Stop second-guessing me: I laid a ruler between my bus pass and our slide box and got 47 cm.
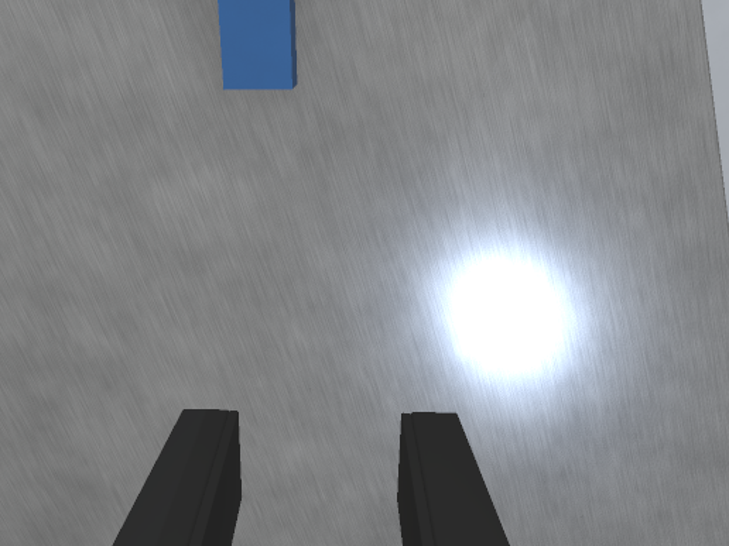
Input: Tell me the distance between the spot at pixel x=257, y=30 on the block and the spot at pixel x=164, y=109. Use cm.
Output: Roughly 8.5 cm
